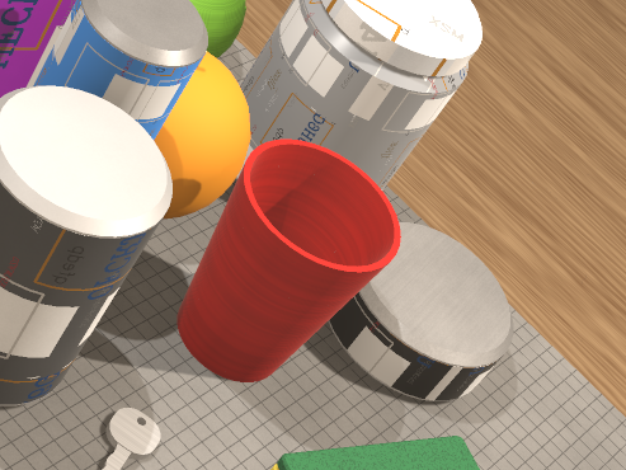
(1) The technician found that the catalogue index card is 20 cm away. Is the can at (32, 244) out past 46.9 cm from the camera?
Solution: Yep.
